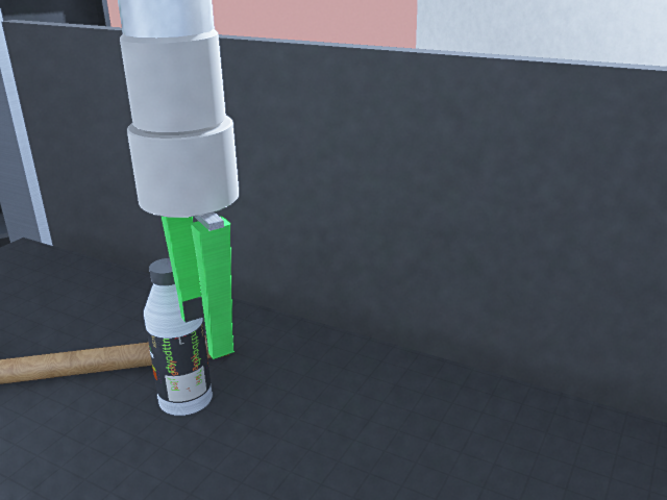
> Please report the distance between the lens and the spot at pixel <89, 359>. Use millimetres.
699 mm.
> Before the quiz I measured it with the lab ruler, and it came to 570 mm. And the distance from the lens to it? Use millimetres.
570 mm.
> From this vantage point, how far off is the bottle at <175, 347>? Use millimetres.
501 mm.
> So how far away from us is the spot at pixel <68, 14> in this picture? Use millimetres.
1782 mm.
